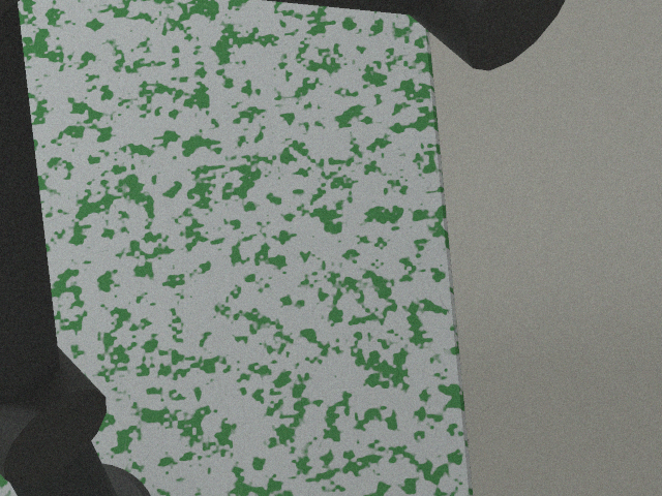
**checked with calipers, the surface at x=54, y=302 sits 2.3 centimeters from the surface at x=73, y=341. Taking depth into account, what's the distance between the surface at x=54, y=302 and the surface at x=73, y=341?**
It's 2.3 centimeters, as stated.

